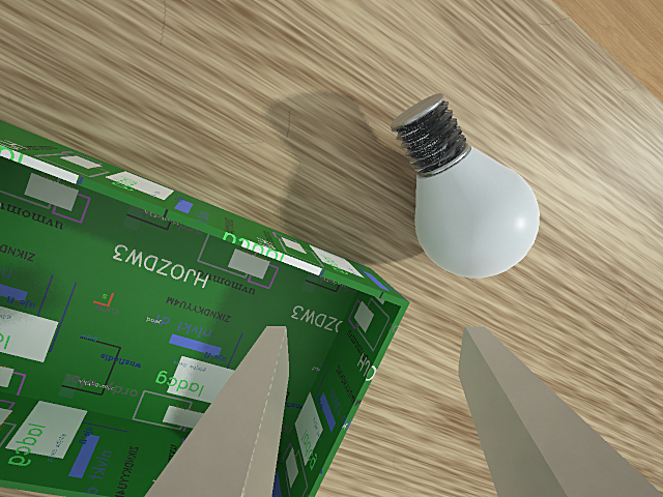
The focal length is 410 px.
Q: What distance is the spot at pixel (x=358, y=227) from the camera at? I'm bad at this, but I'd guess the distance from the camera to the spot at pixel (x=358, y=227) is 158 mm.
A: About 209 mm.
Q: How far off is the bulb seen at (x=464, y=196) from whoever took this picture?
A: About 168 mm.
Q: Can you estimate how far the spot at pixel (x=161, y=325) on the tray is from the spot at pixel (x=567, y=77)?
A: About 242 mm.
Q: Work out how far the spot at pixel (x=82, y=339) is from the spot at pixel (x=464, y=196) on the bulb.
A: About 180 mm.
